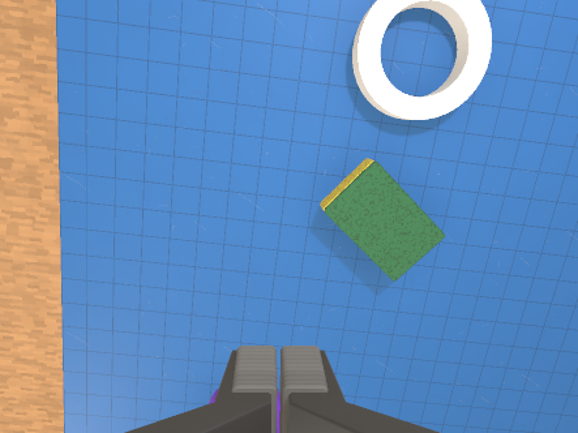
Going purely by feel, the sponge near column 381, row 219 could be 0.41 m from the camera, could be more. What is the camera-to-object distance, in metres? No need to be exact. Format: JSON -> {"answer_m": 0.39}
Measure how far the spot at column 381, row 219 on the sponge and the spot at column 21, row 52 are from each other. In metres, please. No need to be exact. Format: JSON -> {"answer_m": 1.09}
